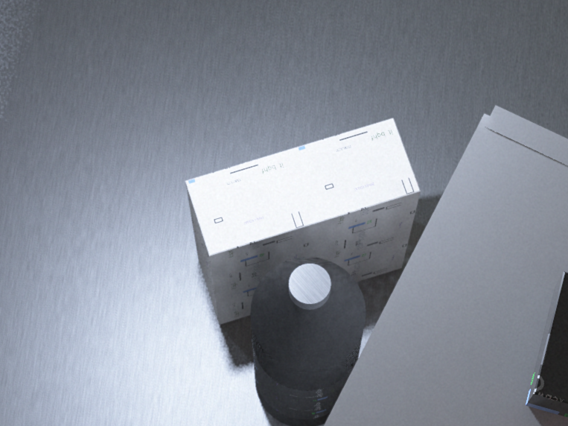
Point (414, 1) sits 1590 millimeters from the camera.
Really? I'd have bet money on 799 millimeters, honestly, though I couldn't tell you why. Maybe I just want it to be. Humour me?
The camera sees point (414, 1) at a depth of 1590 millimeters.
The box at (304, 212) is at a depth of 1295 millimeters.
